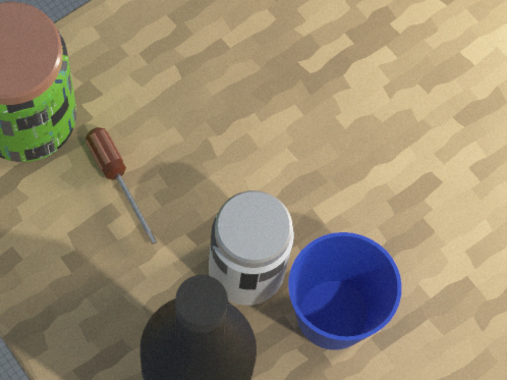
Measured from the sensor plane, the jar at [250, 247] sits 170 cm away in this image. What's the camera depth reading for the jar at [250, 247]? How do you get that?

Distance = 170.0 cm (given)
There's nothing to calculate: the depth is 170.0 cm.
